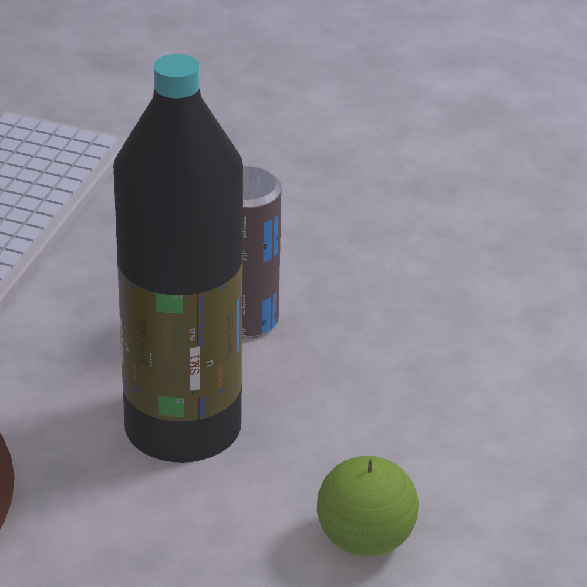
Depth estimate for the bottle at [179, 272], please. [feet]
4.3

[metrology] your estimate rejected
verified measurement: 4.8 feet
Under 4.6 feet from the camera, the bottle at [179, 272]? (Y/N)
N

